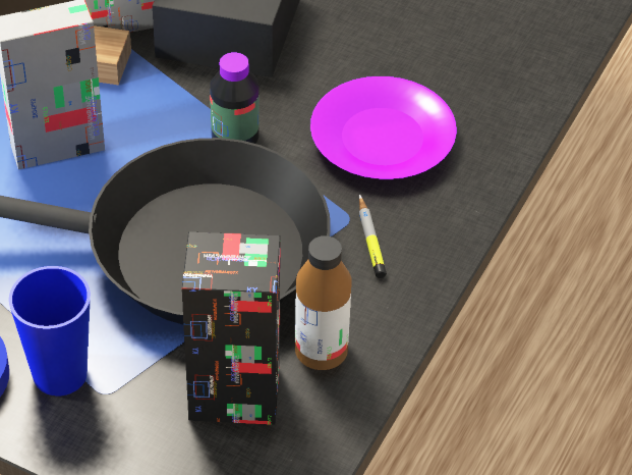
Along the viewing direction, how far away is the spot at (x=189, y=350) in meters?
1.61 m
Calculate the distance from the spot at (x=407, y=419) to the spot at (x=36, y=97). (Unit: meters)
1.03 m
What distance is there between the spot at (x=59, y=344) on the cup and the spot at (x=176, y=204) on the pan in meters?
0.28 m
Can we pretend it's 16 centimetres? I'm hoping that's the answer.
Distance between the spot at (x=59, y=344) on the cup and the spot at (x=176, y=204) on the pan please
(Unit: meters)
0.28 m
